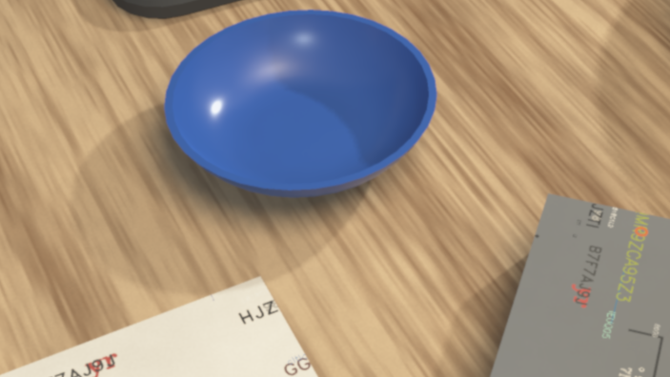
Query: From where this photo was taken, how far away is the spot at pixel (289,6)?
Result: 55.3 centimetres
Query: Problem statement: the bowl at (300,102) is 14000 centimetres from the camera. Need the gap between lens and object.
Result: 14000 centimetres can't be right. It looks like about 50.2 centimetres.
